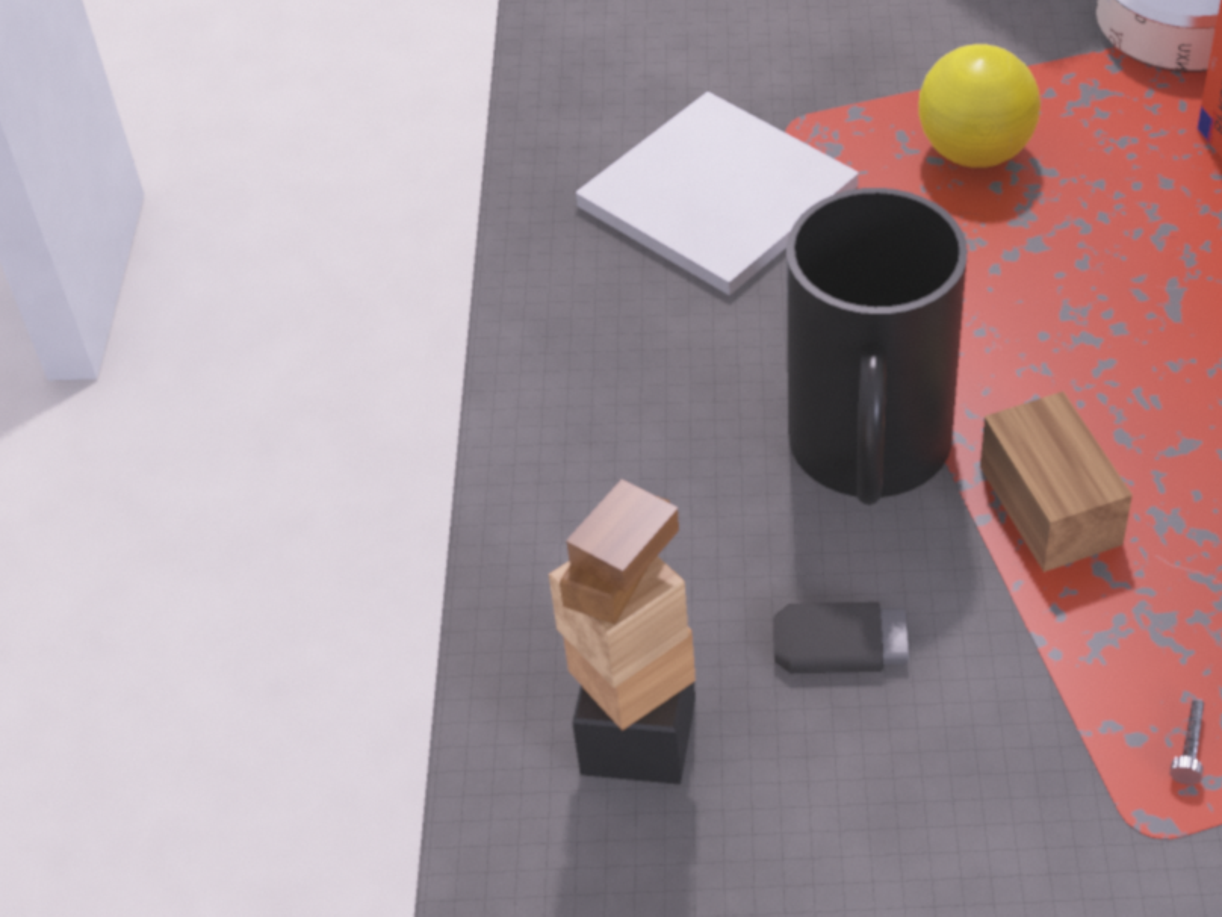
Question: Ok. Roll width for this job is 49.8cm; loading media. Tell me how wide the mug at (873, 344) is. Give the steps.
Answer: Depth ~ 79.1 cm
Edge pixels: (788, 346), (959, 346)
Size in pixels = 959 - 788 = 171 px
Focal length ~ 2050 px
True size = depth * size in pixels / focal length = 79.1 * 171 / 2050 = 6.6 cm
